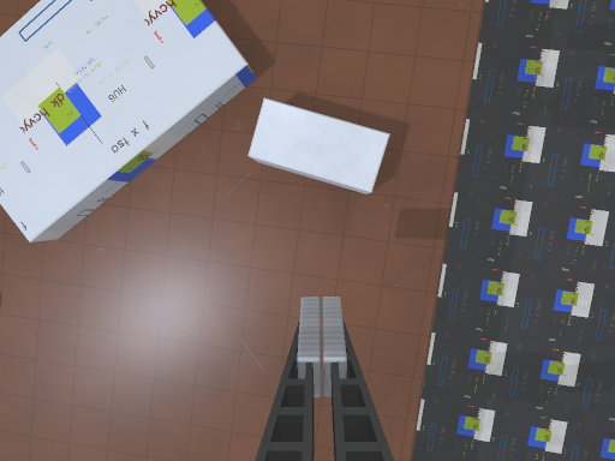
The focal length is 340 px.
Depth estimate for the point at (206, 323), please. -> Roughly 20.5 centimetres.
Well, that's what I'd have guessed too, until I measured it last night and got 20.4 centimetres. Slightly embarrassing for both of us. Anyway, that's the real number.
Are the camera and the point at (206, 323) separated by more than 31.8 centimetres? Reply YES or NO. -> NO.
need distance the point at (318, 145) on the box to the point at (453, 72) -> Straight line: 8.8 centimetres.
